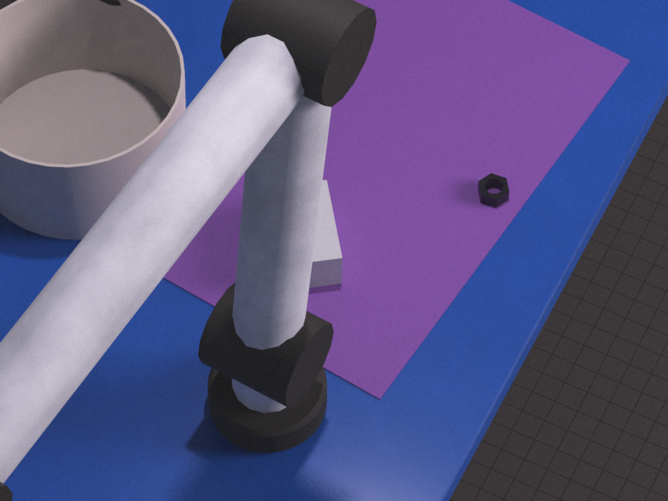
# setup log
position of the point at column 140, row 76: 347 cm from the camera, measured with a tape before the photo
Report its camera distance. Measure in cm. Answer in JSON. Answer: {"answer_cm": 347}
